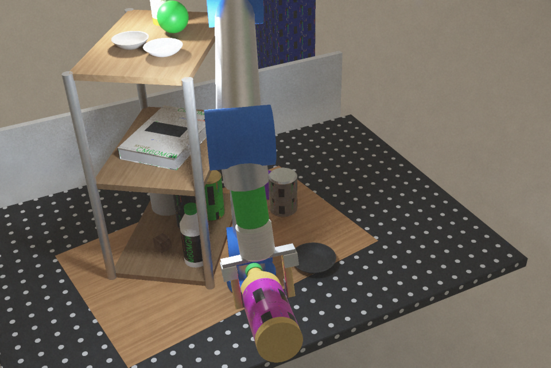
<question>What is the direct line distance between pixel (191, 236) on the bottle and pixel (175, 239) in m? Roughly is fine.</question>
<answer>0.15</answer>
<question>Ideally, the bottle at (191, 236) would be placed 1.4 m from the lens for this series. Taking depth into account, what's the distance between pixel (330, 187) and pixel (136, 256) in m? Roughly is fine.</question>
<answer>0.57</answer>
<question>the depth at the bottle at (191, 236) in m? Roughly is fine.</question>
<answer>1.5</answer>
